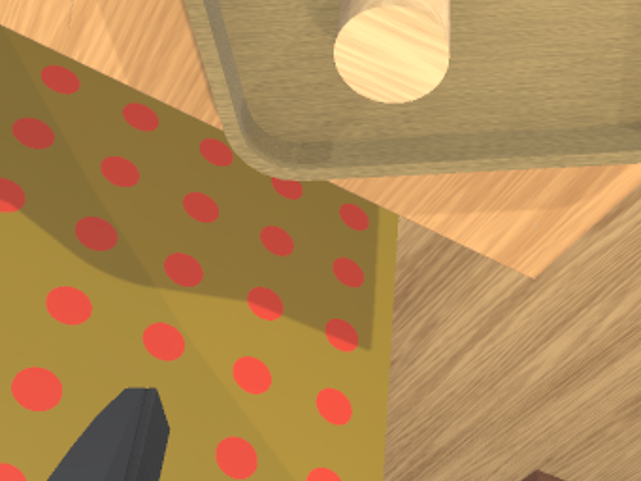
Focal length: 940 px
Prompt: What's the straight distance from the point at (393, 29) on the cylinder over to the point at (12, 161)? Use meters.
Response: 0.246 m

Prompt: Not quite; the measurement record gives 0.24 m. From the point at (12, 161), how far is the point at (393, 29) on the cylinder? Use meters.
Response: 0.24 m

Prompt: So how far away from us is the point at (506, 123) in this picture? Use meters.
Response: 0.29 m

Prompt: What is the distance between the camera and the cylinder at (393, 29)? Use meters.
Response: 0.238 m

